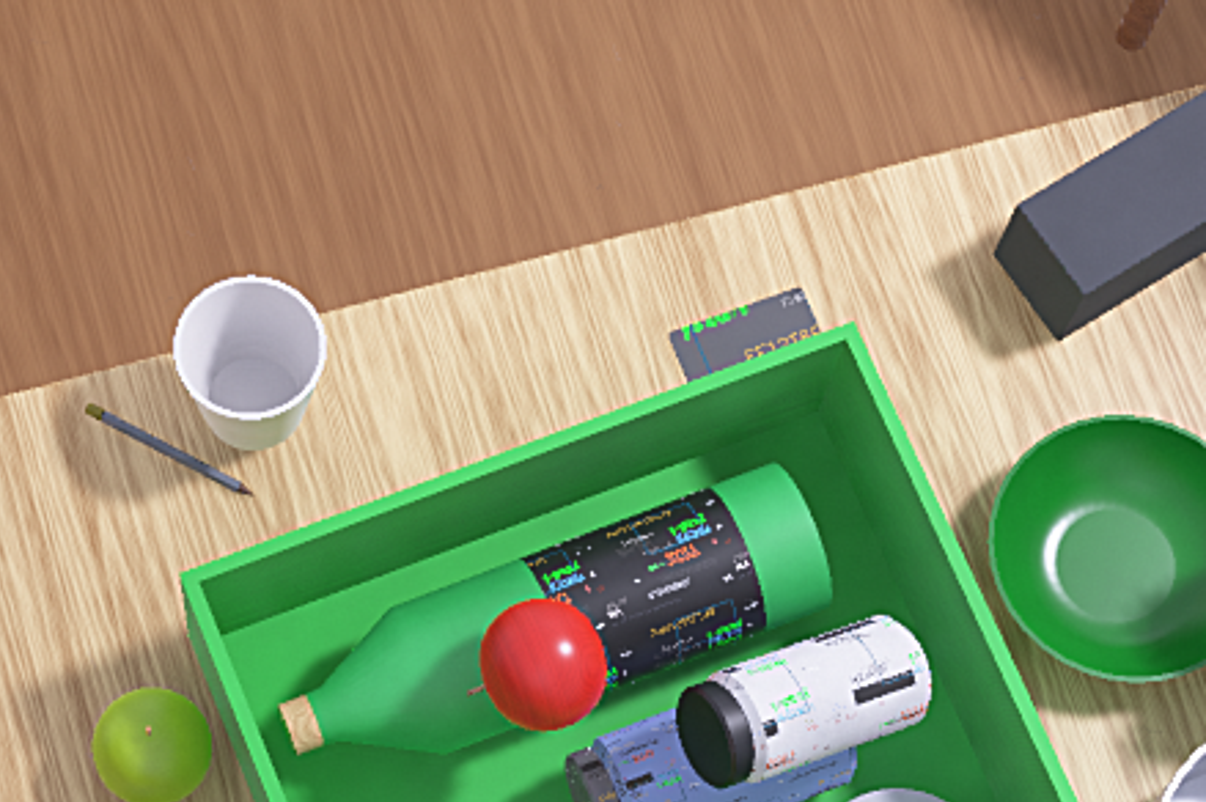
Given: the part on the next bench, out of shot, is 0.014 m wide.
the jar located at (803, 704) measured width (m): 0.06
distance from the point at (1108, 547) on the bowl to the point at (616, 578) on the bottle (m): 0.31
